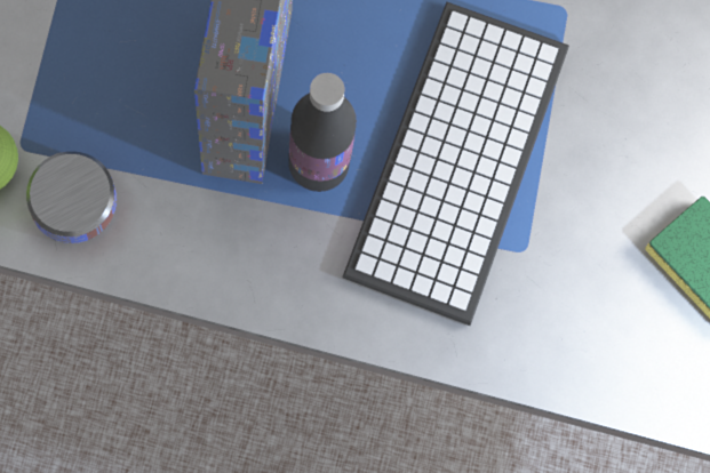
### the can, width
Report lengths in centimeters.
8cm

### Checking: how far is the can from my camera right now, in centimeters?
185cm

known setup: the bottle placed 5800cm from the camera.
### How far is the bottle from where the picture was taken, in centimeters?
About 174cm, going by the photo. Is 5800cm a typo?

